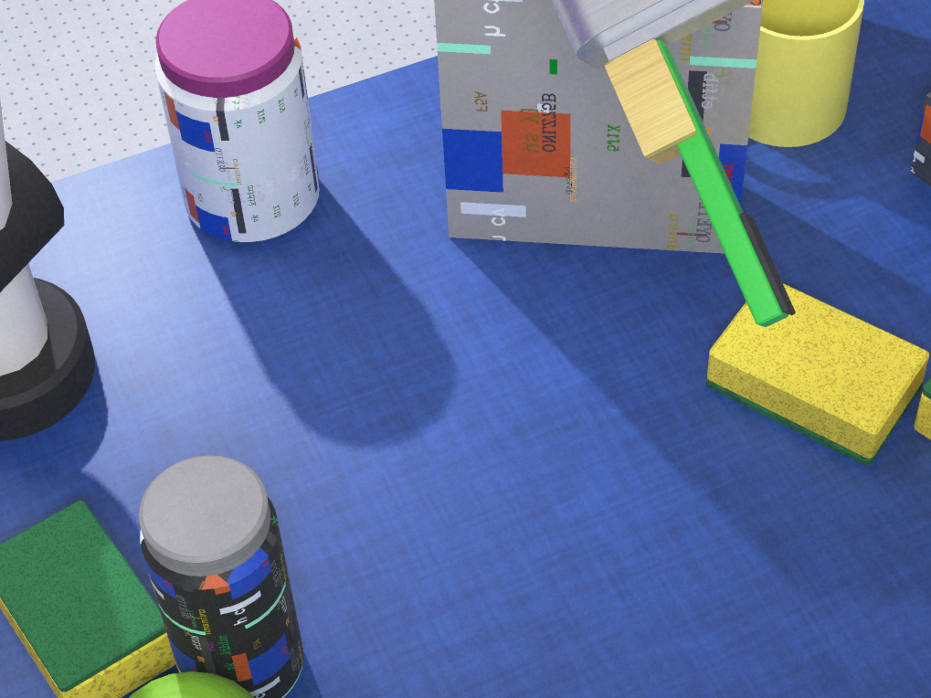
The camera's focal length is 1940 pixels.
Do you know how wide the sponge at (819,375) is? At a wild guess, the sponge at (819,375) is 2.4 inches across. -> 2.8 inches
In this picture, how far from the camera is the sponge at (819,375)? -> 40.5 inches
